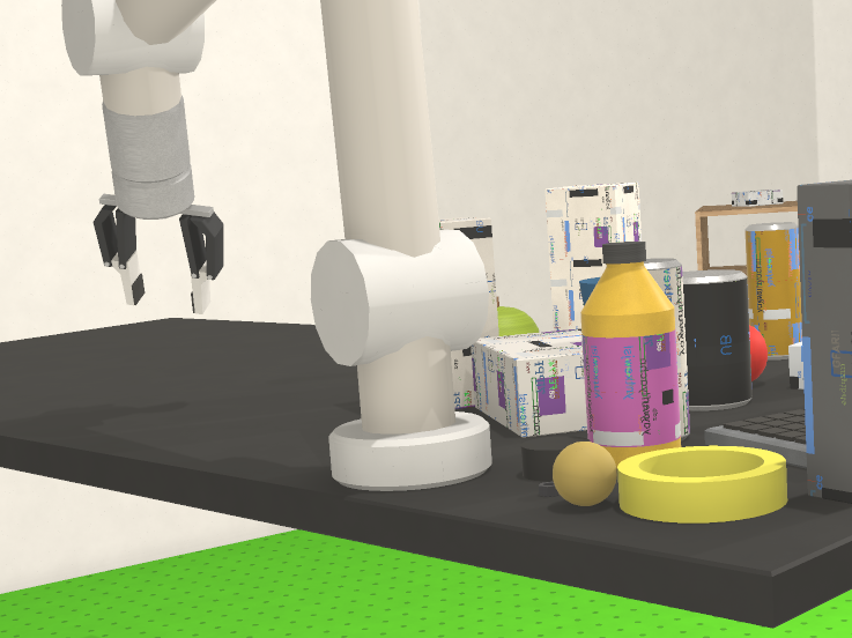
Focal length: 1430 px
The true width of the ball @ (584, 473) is 1.5 inches.
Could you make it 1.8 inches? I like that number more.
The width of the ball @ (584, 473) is 1.5 inches.
